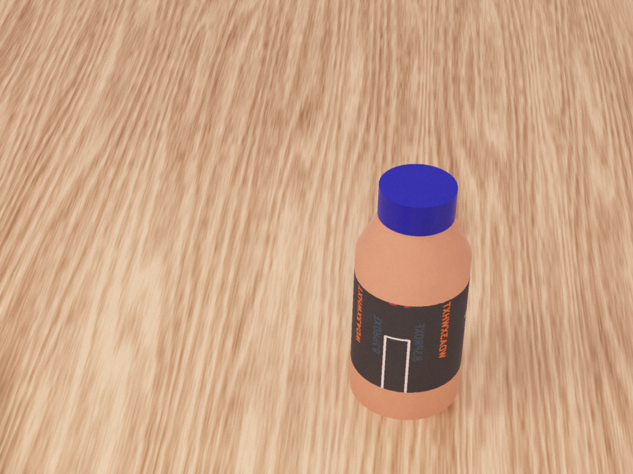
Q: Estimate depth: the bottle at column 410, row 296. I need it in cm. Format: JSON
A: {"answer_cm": 52.9}
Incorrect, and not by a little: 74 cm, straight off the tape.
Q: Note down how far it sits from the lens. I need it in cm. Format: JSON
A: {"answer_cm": 74}
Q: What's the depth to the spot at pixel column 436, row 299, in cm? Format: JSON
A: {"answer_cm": 74.3}
